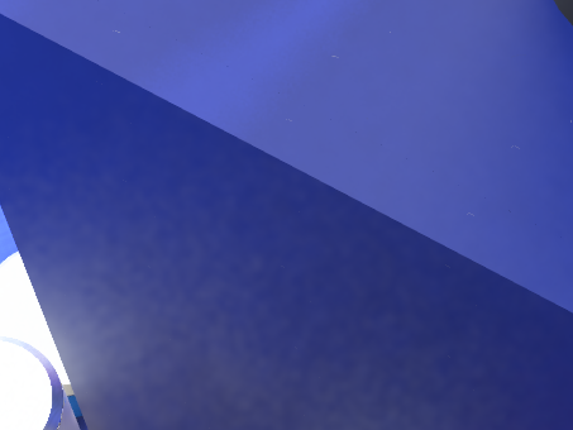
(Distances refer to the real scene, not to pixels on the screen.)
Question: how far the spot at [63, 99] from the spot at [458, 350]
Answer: approx. 13.3 cm

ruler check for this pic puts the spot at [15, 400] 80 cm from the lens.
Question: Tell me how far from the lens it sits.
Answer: 80 cm

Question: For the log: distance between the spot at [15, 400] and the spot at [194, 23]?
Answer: approx. 32.3 cm

